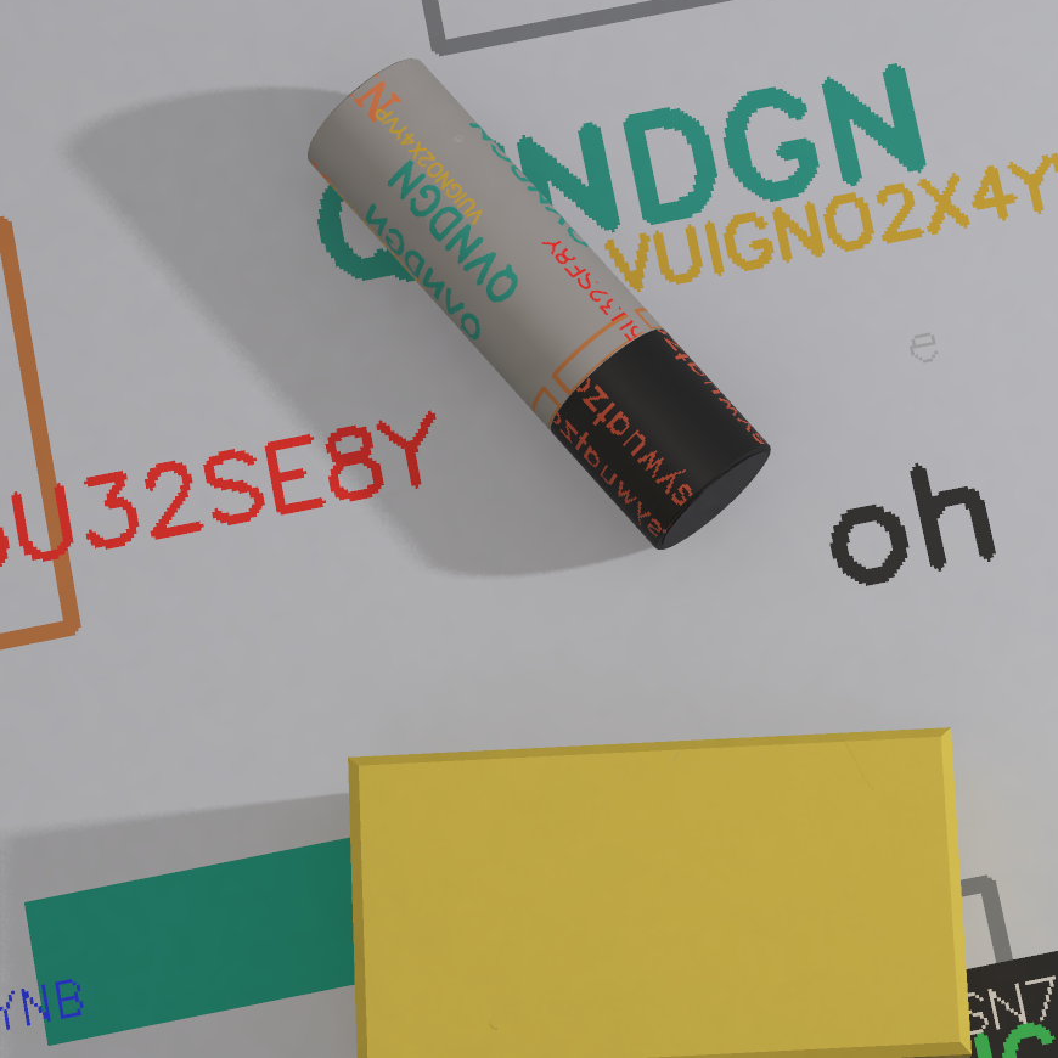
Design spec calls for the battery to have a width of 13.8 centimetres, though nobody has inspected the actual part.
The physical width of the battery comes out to 1.8 centimetres.
